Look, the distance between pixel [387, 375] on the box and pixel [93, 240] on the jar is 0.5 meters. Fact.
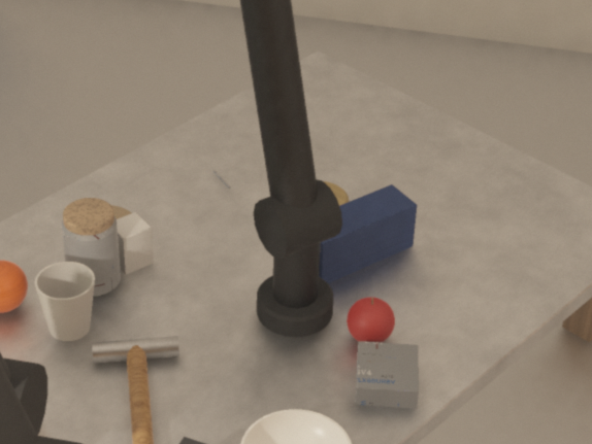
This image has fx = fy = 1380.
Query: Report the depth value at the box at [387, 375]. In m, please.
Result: The camera is 2.03 meters from the box at [387, 375].
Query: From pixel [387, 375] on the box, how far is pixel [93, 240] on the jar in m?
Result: That's given as 0.5 meters.
